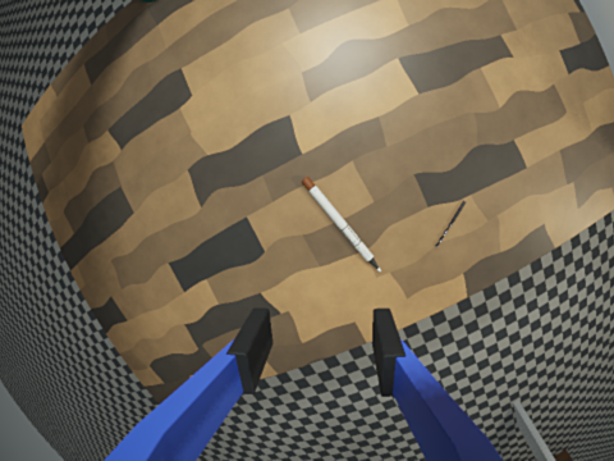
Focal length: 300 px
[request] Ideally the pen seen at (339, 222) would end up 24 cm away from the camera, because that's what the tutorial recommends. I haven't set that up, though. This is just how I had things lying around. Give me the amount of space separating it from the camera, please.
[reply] 33.3 cm
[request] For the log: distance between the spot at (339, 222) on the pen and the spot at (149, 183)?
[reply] 25.6 cm
